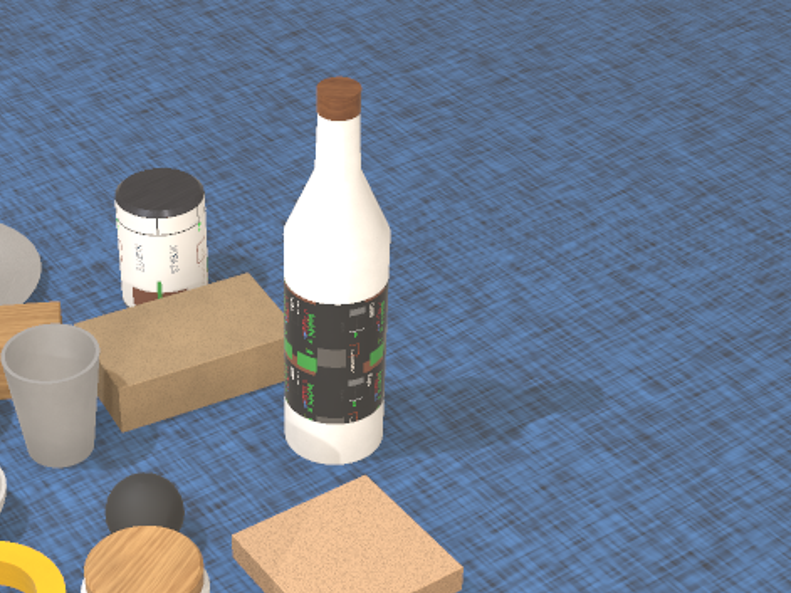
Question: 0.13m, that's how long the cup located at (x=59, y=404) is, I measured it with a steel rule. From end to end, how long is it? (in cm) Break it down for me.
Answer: Actual span = 13.0 cm (from the question)
There's nothing to calculate: the length is 13.0 cm.
